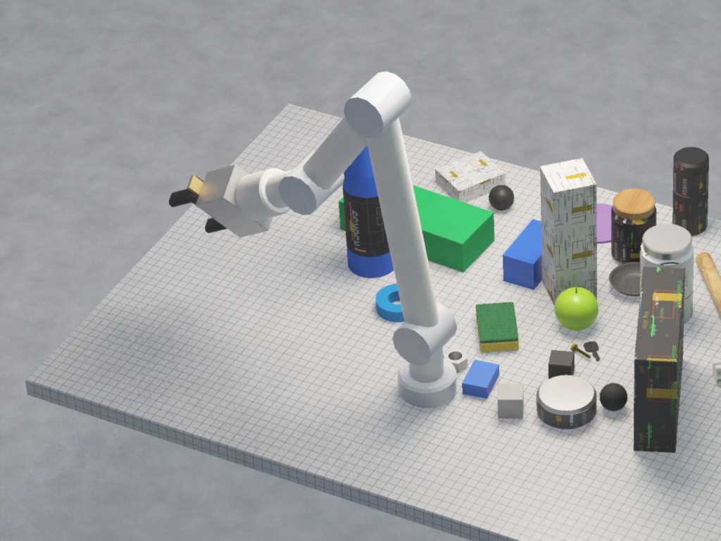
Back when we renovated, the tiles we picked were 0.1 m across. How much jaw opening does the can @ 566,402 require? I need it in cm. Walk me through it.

Distance from the camera ≈ 423.9 cm
Opposite edges: (536, 402), (596, 402)
Apparent size = 596 - 536 = 60 px
Focal length ≈ 3020 px
Real size = distance from the camera * apparent size / focal length = 423.9 * 60 / 3020 = 8.4 cm
